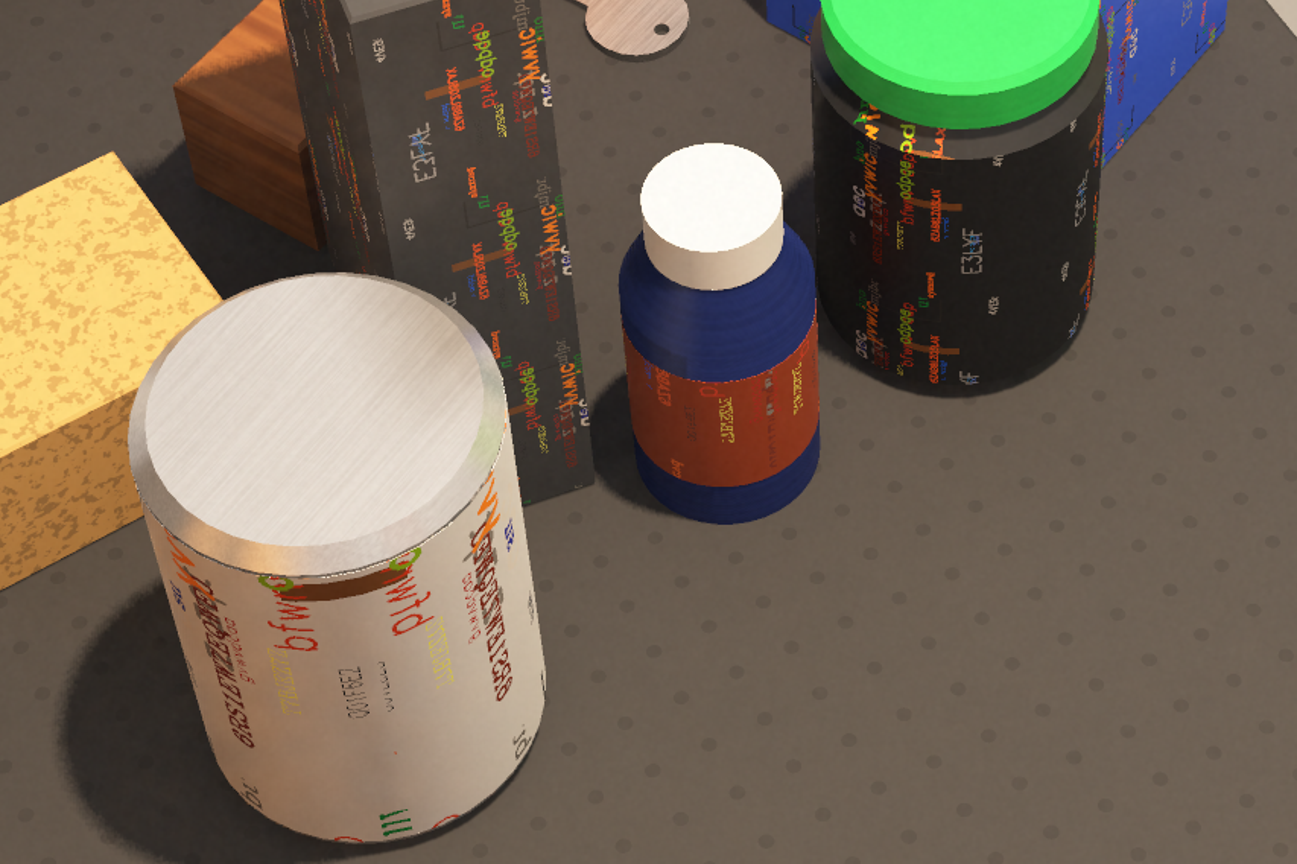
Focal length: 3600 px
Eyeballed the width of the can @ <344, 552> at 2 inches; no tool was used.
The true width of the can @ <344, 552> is 2.8 inches.
